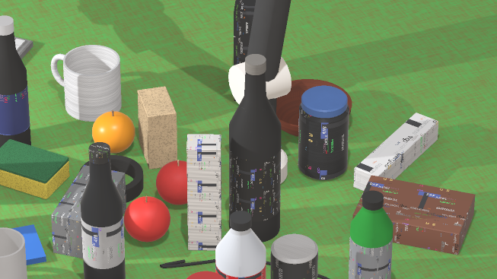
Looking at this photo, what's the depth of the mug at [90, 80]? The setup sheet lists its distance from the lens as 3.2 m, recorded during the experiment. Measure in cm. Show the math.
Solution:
Depth = 320.0 cm (as stated)
No estimate is needed, so the answer is 320.0 cm.
